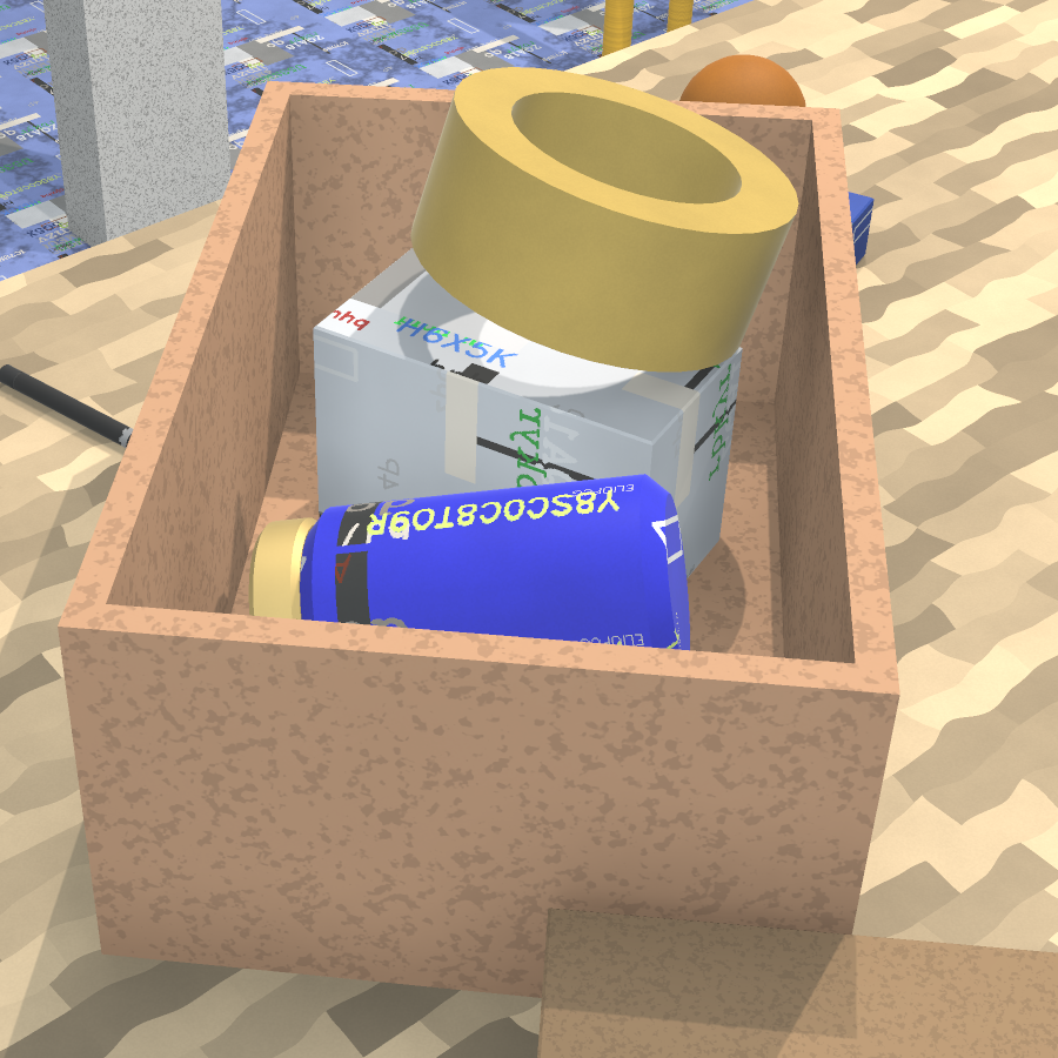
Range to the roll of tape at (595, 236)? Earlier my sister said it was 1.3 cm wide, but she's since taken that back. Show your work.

Actual size ~ 10.9 cm
Opposite edges: (434, 159), (765, 283)
Size in the image = sqrt((765 - 434)**2 + (283 - 159)**2) = 353 px
Focal length ~ 2060 px
Depth = focal length * actual size / size in the image = 2060 * 10.9 / 353 = 63.6 cm
